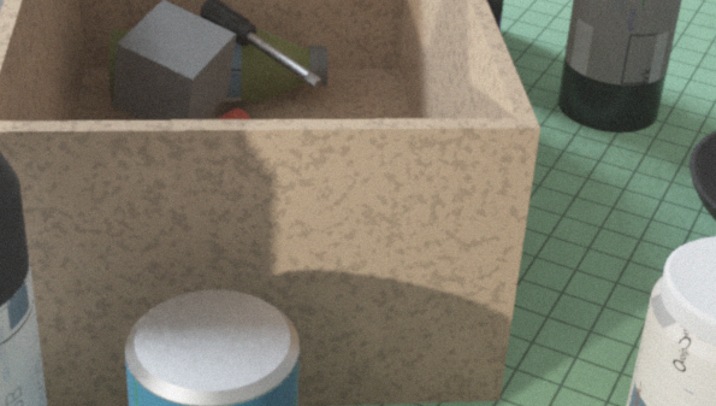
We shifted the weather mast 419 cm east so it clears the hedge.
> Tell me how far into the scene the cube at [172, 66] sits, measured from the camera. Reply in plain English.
Depth: 78.6 cm.
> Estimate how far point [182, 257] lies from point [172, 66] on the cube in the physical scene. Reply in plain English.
I'd say 22.6 cm.
